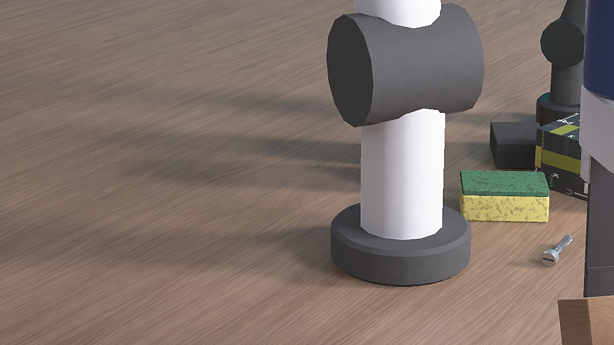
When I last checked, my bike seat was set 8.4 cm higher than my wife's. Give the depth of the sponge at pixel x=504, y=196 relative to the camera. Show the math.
Actual size ≈ 8.7 cm
Opposite edges: (459, 195), (548, 197)
Size in the image = √((548 - 459)² + (197 - 195)²) = 89 px
Focal length ≈ 1260 px
Distance from the camera = focal length × actual size / size in the image = 1260 × 8.7 / 89 = 123.2 cm
